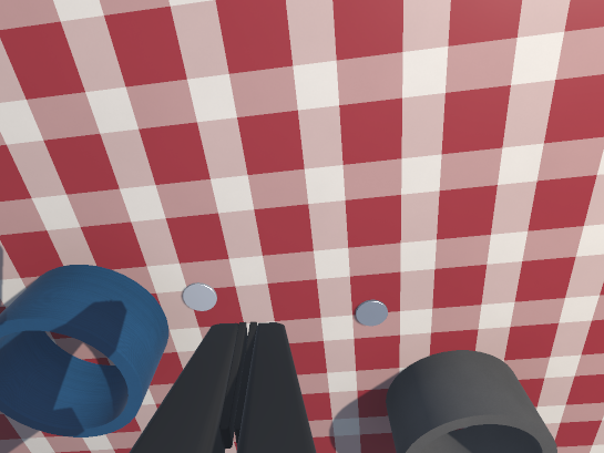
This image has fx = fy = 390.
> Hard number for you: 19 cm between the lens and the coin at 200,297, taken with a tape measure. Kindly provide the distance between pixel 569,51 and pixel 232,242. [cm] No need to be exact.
15
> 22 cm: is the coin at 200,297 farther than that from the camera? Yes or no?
No.
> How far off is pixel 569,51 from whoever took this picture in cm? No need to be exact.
14
